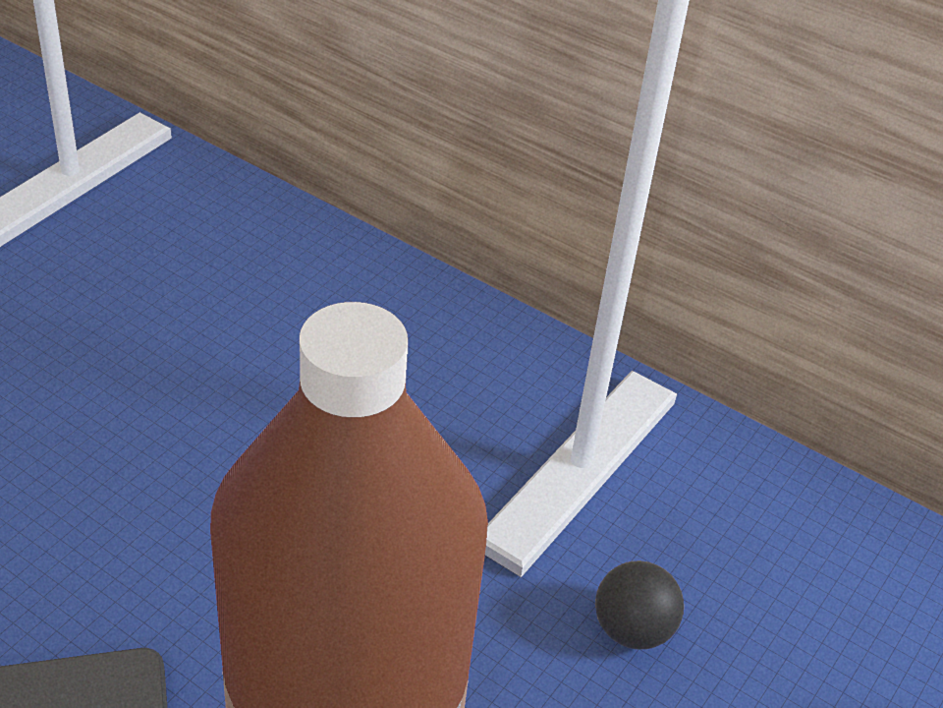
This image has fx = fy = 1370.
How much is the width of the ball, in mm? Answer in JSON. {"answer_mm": 41}
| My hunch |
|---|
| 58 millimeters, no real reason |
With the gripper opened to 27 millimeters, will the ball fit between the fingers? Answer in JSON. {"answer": false}
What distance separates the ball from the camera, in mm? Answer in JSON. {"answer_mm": 651}
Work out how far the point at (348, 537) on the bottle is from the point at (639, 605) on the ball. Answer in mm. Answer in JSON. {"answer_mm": 295}
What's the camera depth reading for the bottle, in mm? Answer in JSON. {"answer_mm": 395}
